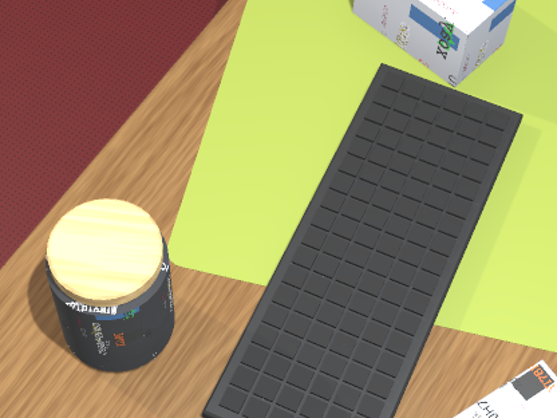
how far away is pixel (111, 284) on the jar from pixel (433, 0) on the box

roughly 15.2 inches

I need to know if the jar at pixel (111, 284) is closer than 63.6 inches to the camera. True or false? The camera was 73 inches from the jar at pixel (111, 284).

false

